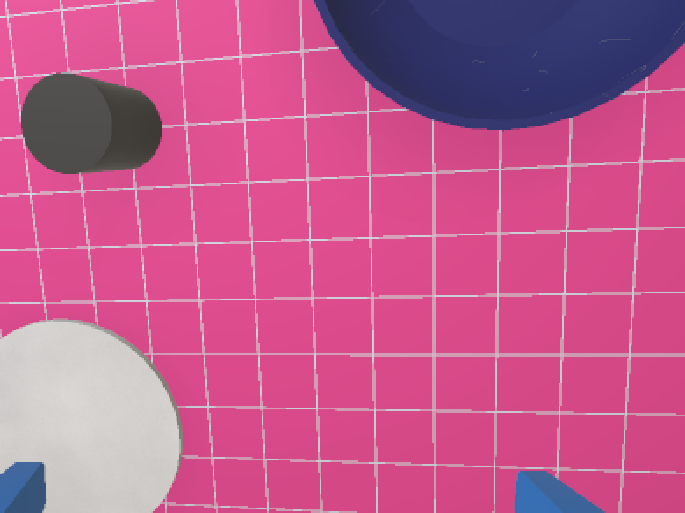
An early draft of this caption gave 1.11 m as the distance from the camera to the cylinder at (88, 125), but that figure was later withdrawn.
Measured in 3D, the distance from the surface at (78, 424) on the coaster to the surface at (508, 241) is 0.2 m.
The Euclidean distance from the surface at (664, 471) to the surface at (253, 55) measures 0.22 m.
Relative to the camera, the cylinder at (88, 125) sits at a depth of 0.21 m.
